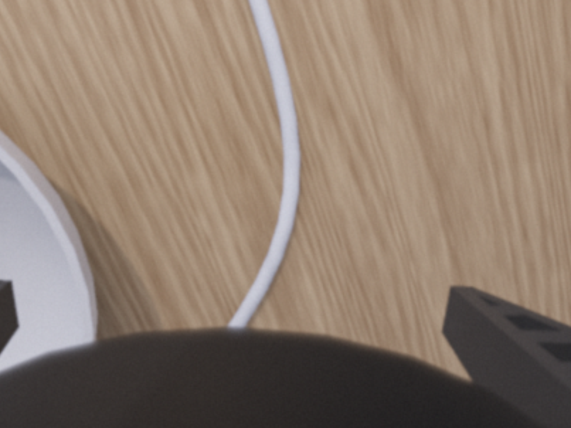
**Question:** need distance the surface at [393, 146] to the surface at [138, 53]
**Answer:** 10.4 cm

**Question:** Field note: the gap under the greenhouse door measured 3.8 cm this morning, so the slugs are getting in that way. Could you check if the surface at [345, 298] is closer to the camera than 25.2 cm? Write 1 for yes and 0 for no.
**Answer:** 1

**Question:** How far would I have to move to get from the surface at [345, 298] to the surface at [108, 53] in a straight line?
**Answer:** 13.8 cm

